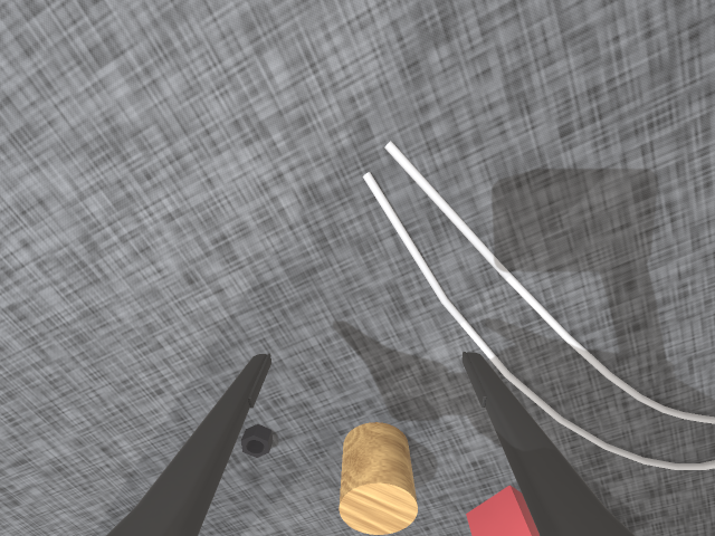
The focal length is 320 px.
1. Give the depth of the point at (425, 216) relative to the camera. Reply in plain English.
The depth is 147 millimetres.
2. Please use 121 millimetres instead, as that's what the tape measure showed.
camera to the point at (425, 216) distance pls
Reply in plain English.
According to the information above, 121 millimetres.
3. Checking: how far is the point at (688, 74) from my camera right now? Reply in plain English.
It's 103 millimetres away.
